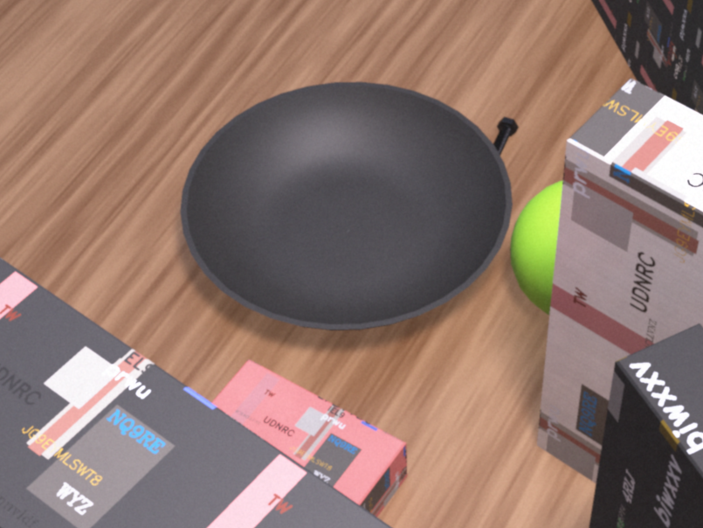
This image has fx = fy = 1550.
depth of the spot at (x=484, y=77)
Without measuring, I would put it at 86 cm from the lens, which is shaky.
83 cm.
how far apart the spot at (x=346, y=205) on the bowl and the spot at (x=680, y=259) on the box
26.8 cm.
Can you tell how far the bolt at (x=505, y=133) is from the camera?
79.4 cm.
